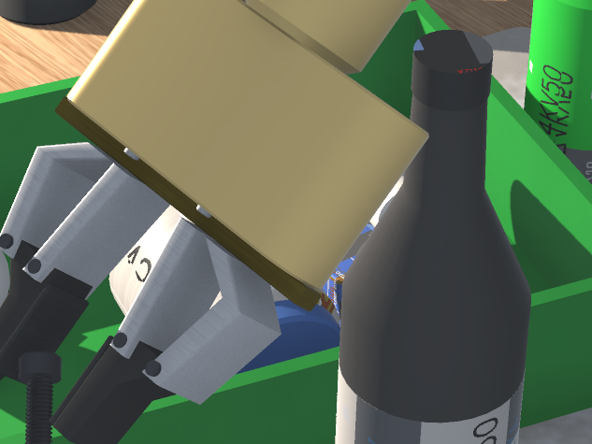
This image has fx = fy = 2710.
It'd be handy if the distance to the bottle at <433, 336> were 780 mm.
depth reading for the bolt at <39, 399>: 791 mm.
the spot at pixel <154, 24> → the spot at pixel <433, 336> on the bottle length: 289 mm.
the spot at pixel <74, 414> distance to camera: 774 mm.
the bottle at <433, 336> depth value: 1050 mm.
